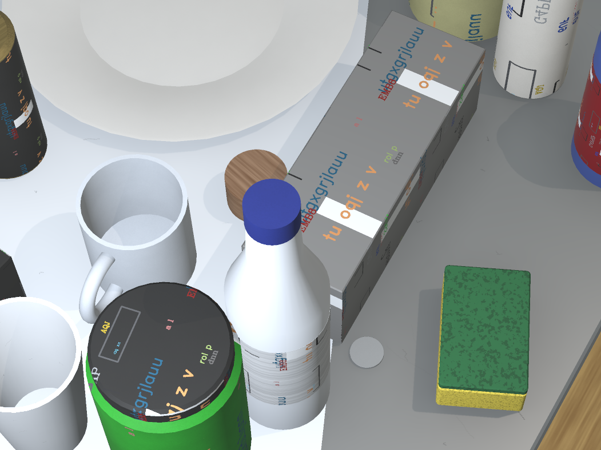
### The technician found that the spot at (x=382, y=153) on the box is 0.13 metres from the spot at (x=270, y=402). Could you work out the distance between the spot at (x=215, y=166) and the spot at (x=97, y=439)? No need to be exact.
0.16 metres.

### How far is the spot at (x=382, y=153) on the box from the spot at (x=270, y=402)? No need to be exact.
0.13 metres.

